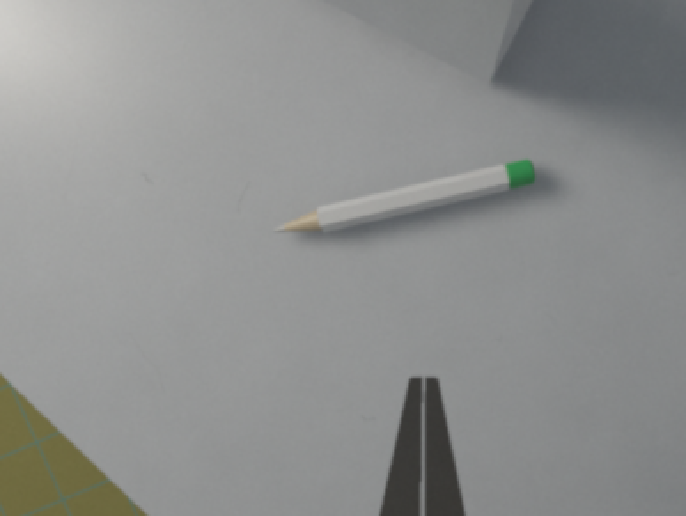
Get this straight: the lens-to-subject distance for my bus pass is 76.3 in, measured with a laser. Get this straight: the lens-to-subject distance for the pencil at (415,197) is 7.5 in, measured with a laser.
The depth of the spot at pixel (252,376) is 8.5 in.
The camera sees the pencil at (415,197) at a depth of 7.5 in.
